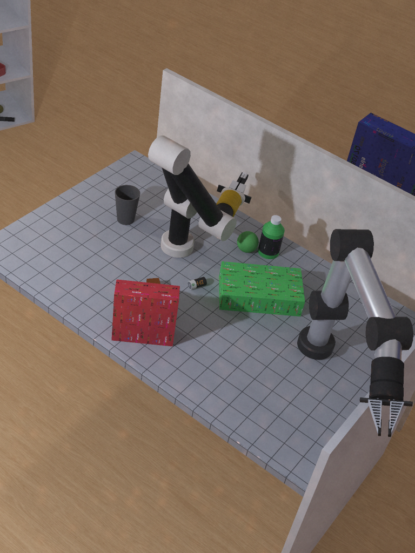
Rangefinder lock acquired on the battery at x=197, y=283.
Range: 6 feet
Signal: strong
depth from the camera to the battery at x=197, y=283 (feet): 6
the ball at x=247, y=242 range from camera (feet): 6
